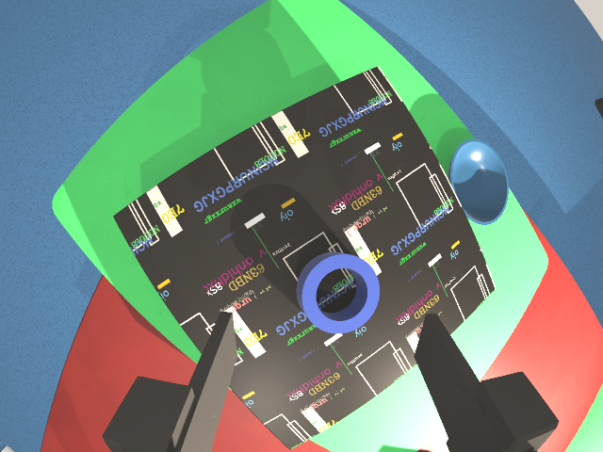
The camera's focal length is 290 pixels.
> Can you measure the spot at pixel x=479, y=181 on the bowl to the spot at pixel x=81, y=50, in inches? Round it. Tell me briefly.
It comes to 59 inches.
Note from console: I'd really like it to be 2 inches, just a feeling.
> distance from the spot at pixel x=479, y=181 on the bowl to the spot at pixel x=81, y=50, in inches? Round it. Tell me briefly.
I'd say 59 inches.
